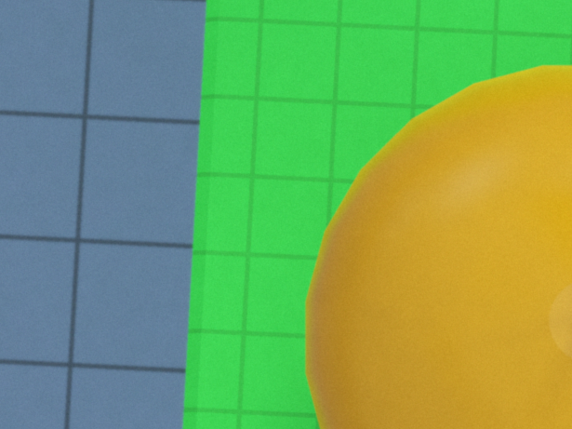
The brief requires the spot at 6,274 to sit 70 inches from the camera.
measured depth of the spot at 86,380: 50 inches
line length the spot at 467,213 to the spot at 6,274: 31 inches
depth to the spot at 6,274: 50 inches
